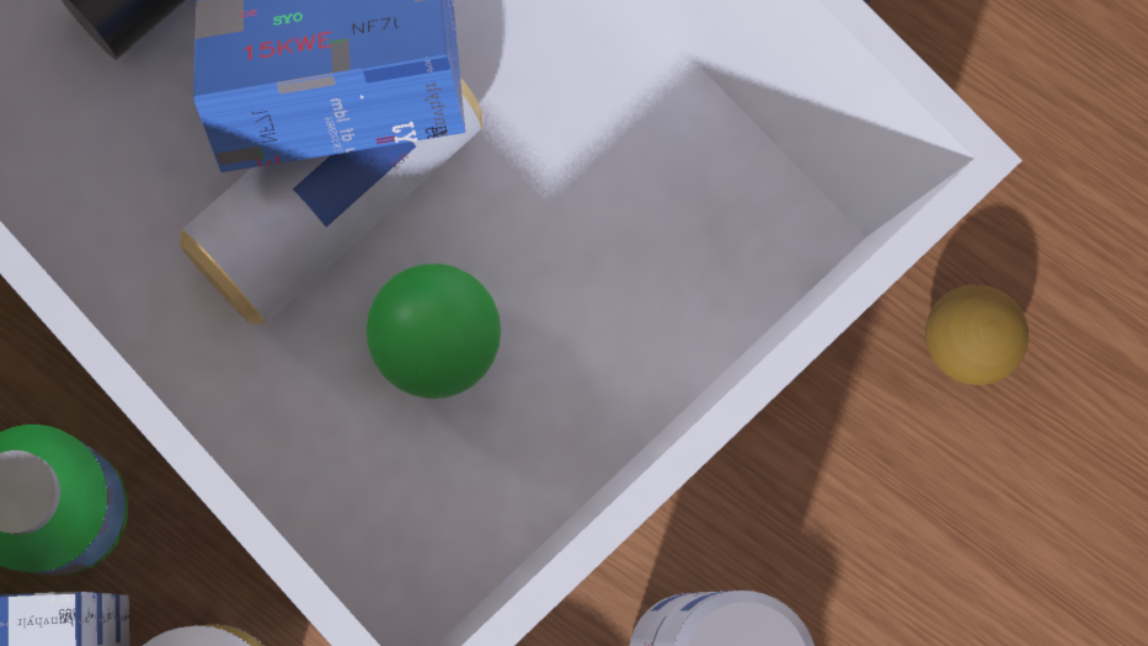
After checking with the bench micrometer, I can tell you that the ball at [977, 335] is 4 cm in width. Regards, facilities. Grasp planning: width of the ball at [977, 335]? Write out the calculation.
Actual size = 4.0 cm, as given
Answer: 4.0 cm
